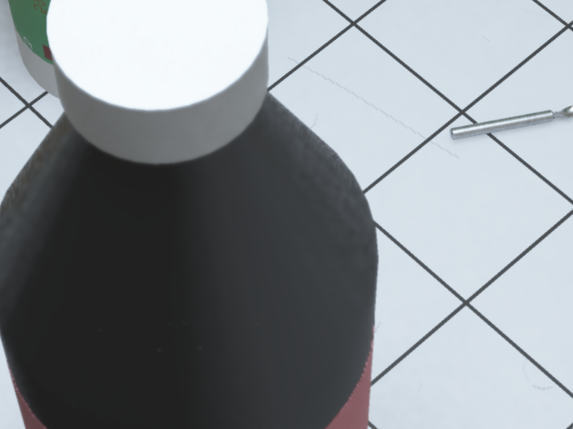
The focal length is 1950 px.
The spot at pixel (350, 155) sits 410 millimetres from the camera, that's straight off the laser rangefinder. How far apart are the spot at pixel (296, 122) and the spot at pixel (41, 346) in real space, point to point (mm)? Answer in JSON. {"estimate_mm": 43}
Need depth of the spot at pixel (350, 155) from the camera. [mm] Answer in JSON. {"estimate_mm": 410}
